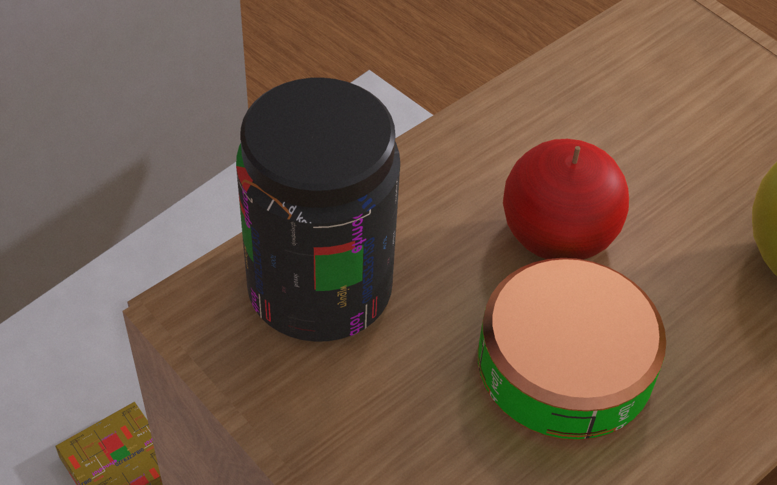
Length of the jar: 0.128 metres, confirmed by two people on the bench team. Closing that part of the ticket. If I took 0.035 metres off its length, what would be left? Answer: 0.093 metres
